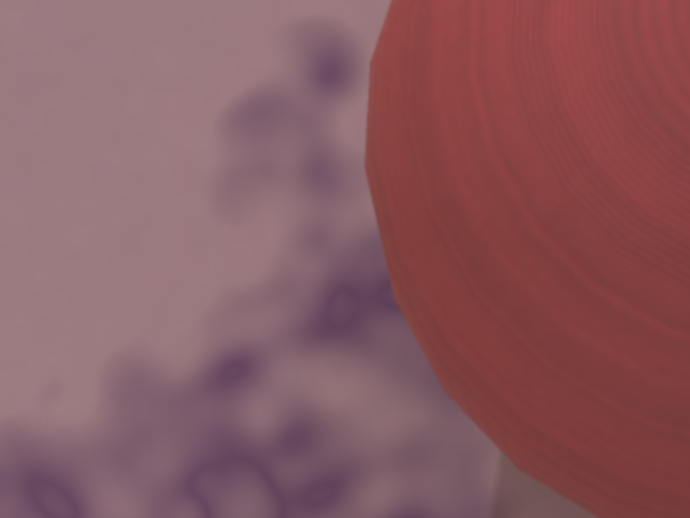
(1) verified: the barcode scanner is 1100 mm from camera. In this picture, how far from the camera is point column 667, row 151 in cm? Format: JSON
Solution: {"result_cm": 24.4}
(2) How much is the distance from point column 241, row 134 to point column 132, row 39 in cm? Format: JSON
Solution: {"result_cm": 1.7}
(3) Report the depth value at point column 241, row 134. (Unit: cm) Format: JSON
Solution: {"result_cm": 32.3}
